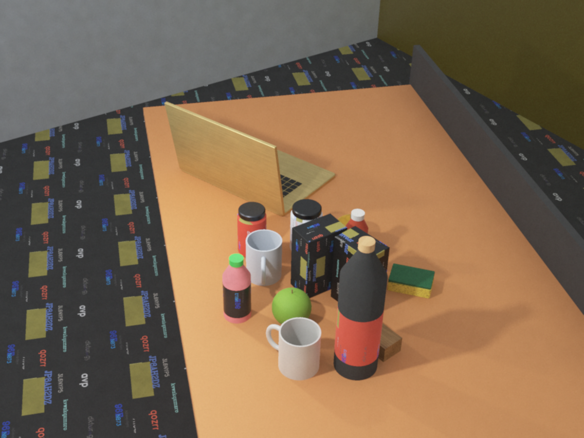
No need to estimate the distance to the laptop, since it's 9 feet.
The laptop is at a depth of 9 feet.
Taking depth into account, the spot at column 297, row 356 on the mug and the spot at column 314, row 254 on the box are 1 foot apart.
